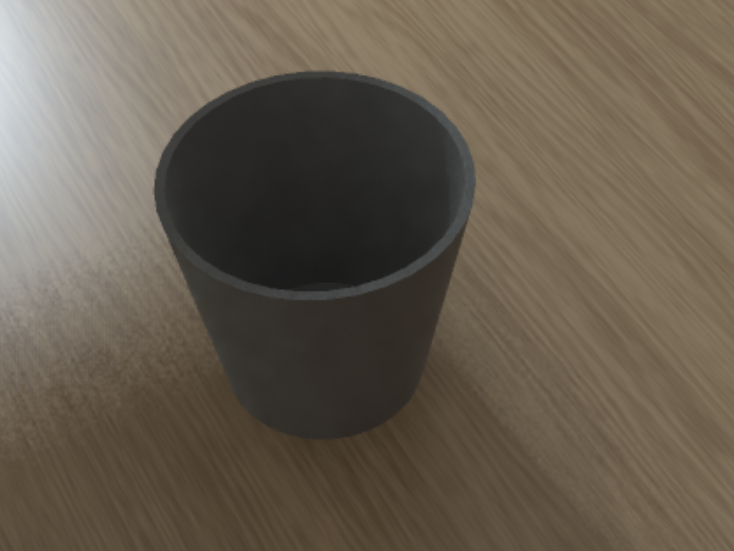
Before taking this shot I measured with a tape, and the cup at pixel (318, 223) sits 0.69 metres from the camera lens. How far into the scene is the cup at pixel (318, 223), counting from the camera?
0.69 metres
